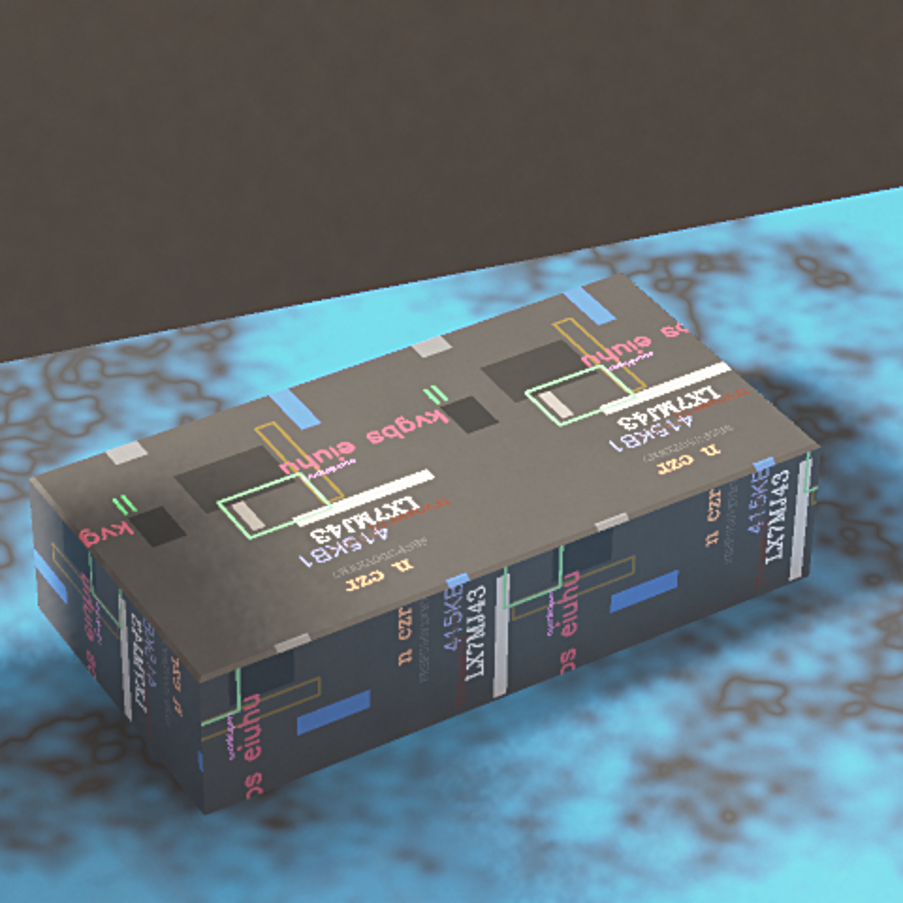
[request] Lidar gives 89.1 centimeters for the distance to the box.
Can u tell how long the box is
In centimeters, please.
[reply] 19.2 centimeters.
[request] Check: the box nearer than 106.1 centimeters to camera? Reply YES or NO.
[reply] YES.
